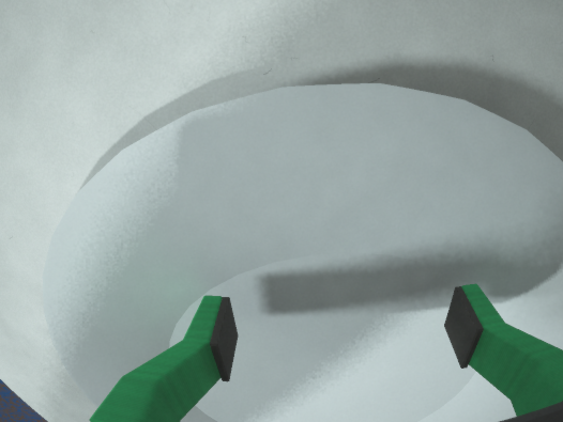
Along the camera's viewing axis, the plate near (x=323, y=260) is 110 millimeters out.
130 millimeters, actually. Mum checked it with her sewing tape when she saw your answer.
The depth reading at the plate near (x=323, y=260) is 130 millimeters.
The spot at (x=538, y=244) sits 114 millimeters from the camera.
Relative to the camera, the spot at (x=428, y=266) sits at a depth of 130 millimeters.
